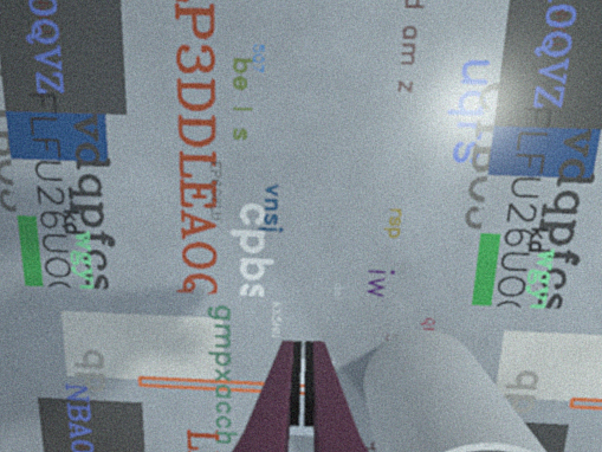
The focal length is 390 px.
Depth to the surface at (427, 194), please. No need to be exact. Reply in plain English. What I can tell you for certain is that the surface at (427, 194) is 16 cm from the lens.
Seen from the camera, the surface at (427, 194) lies at a depth of 16 cm.
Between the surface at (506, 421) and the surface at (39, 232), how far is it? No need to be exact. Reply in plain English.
The Euclidean distance from the surface at (39, 232) to the surface at (506, 421) measures 19 cm.
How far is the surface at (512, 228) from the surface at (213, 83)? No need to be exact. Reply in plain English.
From the surface at (512, 228) to the surface at (213, 83) it is 14 cm.
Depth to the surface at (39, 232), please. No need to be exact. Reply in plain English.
The camera is separated from the surface at (39, 232) by 17 cm.
